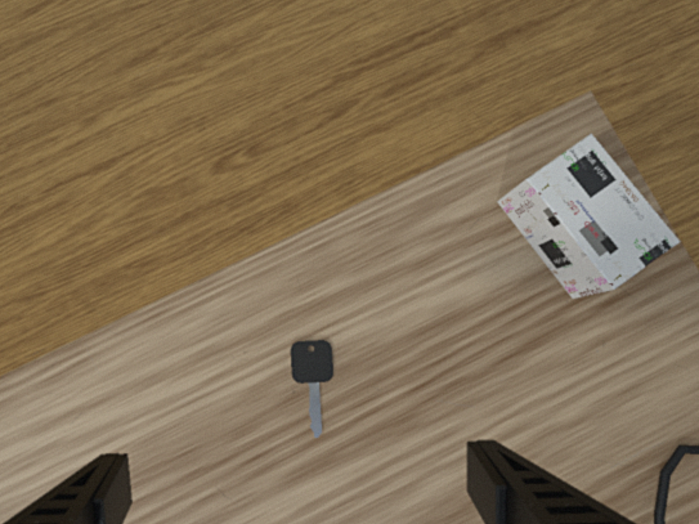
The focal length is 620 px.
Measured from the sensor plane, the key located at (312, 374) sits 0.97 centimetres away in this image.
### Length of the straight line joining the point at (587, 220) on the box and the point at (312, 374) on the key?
17.6 centimetres

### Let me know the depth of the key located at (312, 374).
I think there's been a mix-up: it looks like 37.3 centimetres, not 0.97 centimetres.

